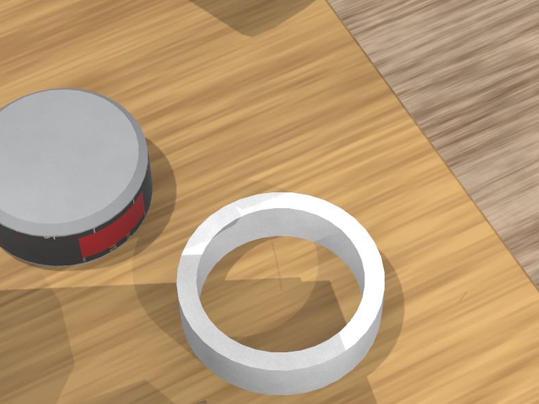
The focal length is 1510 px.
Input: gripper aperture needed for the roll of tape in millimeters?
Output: 92 millimeters
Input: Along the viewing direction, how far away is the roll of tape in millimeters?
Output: 712 millimeters
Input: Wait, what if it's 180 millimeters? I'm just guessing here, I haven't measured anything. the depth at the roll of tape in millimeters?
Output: 712 millimeters
